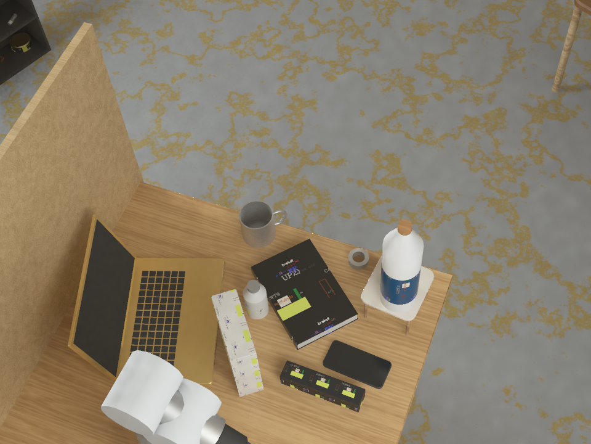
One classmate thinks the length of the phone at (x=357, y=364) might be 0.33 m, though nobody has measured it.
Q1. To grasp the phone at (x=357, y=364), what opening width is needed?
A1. 0.07 m.

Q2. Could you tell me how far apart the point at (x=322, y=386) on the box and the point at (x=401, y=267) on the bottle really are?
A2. 0.36 m.

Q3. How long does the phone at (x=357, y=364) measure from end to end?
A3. 0.15 m.

